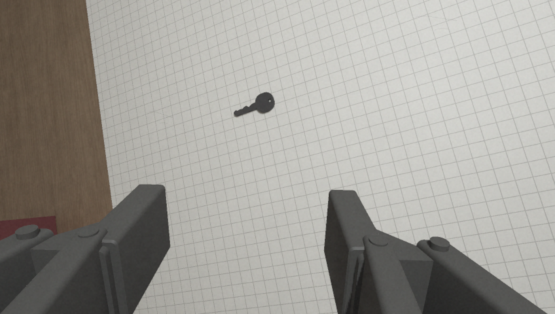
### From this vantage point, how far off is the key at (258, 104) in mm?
392 millimetres, roughly.

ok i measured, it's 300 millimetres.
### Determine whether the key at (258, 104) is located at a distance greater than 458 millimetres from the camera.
no

